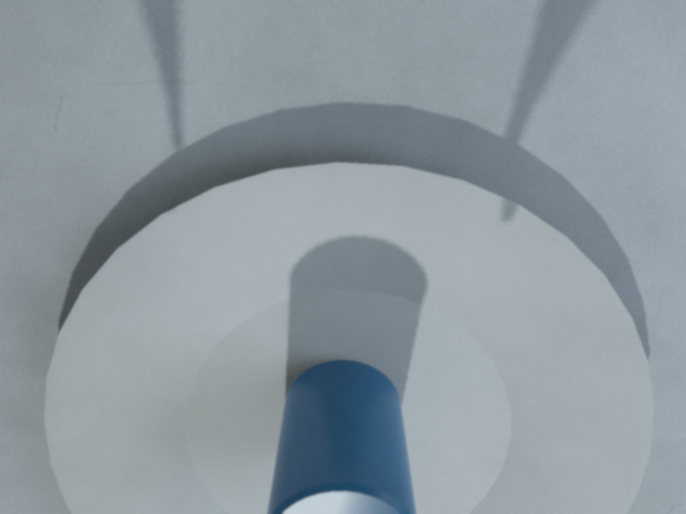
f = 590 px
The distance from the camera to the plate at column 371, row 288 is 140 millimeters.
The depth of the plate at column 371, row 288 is 140 millimeters.
